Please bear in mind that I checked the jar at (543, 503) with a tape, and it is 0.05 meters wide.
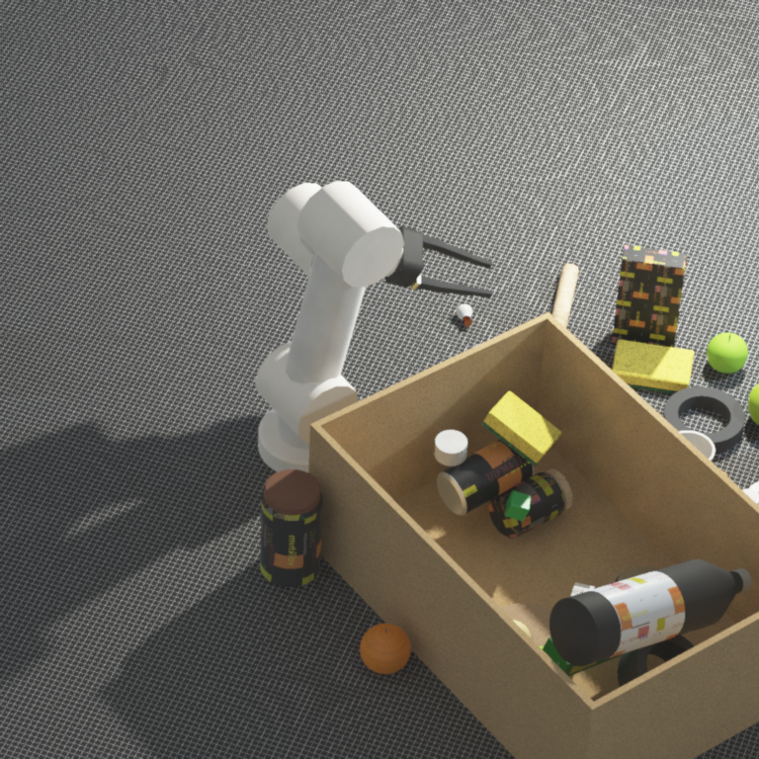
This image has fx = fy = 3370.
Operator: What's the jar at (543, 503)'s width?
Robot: The stated value is 0.05 meters.
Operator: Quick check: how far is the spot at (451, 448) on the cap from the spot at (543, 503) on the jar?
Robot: Straight line: 0.13 meters.
